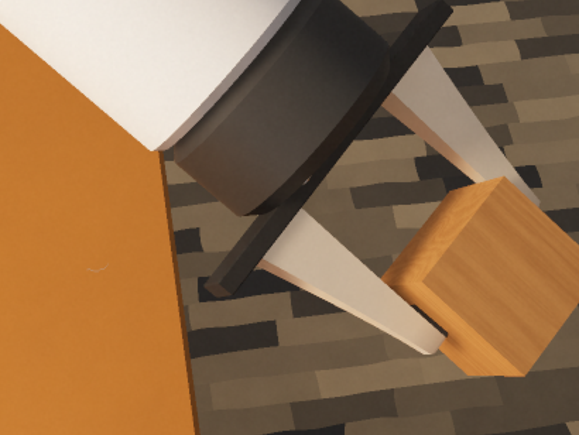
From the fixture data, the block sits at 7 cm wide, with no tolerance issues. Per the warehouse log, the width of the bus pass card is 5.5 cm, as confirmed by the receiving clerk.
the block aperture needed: 7 cm
